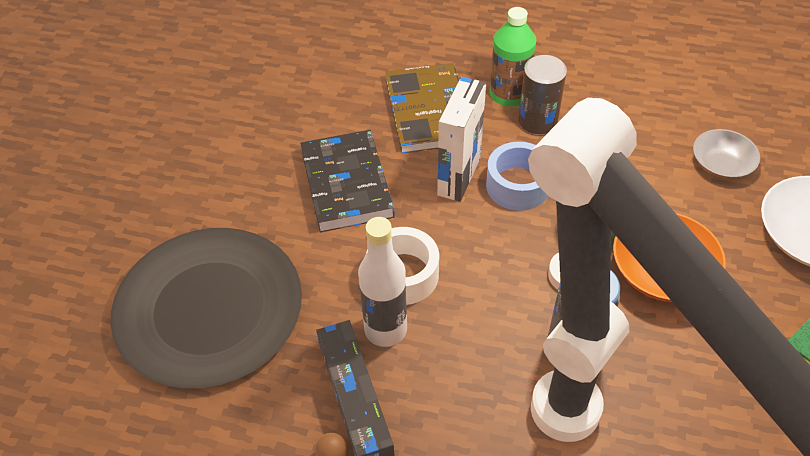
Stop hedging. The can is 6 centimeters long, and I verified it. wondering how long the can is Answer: 6 centimeters.
